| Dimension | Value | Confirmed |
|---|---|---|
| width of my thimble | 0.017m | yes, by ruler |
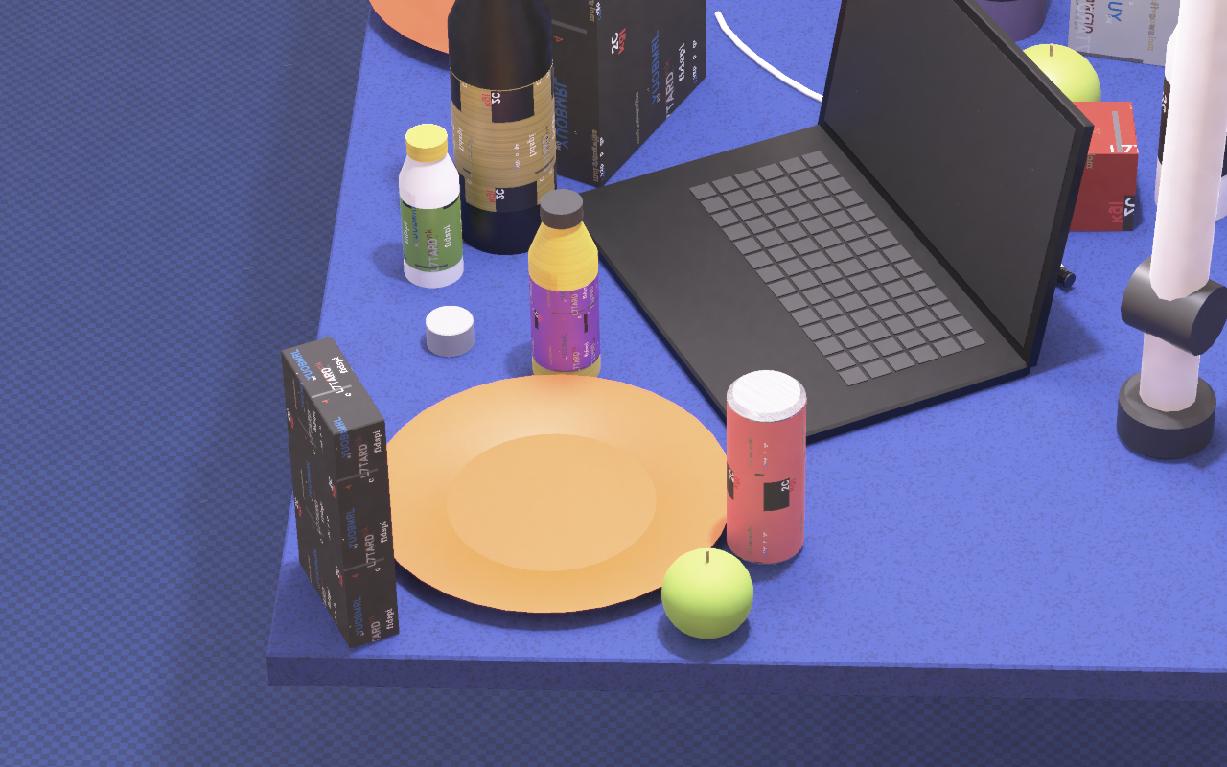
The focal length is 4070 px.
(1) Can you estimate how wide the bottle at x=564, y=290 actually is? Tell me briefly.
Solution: For the bottle at x=564, y=290, the width is 0.05m.
